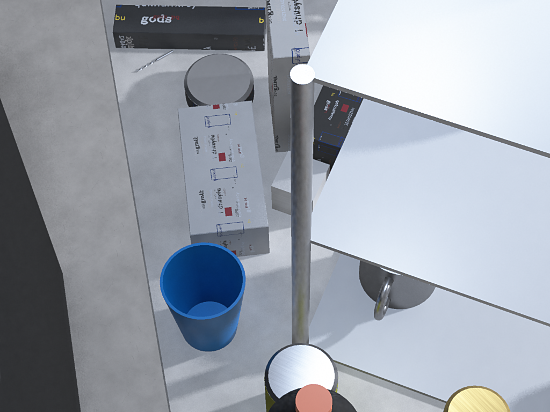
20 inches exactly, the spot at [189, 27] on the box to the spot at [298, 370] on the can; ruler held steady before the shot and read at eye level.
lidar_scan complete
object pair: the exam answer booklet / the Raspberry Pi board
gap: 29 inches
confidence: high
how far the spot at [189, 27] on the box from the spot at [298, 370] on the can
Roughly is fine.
20 inches
